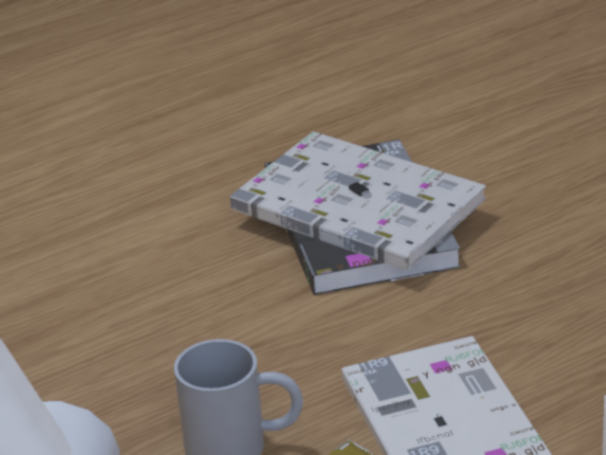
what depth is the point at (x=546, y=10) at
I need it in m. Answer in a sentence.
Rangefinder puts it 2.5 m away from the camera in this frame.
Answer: It's 2.5 m, as stated.
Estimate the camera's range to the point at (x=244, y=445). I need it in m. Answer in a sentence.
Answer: That's 1.74 m.
